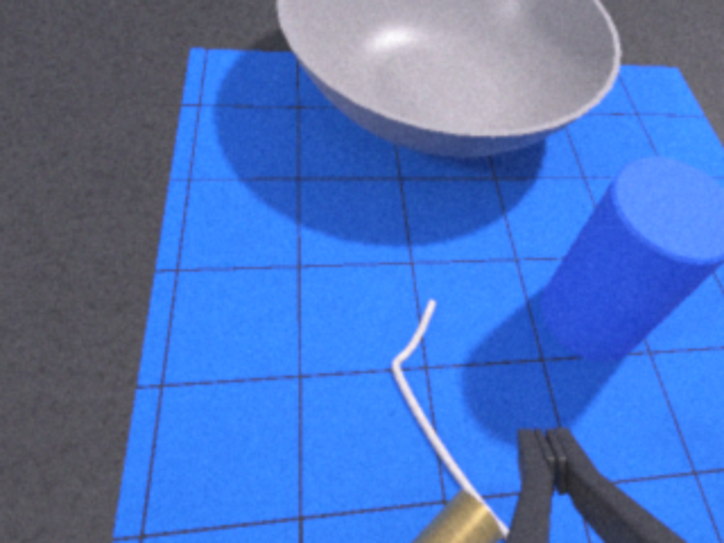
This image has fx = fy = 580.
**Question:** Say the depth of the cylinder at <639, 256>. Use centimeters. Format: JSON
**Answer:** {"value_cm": 19.3}

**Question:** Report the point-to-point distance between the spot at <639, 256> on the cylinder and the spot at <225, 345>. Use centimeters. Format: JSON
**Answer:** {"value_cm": 16.6}

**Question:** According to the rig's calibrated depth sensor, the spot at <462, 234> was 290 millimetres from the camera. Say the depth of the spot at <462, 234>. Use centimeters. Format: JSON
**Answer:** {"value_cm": 29}

